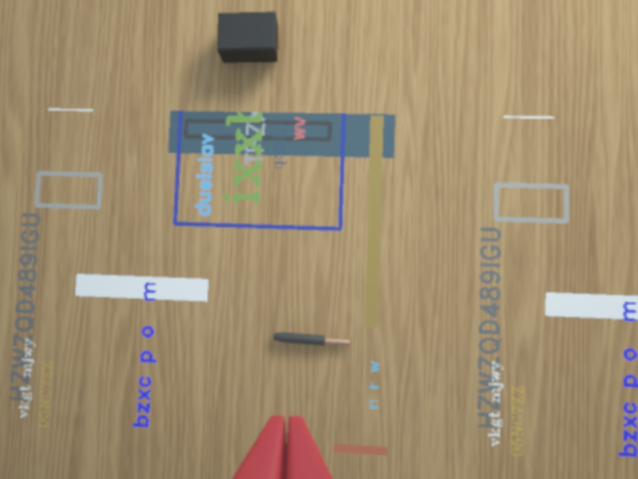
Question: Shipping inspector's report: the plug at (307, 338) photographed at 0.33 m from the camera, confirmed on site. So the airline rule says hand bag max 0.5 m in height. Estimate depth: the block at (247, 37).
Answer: about 0.327 m

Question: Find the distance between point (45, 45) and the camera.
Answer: about 0.351 m

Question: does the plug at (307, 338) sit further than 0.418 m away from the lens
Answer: nope

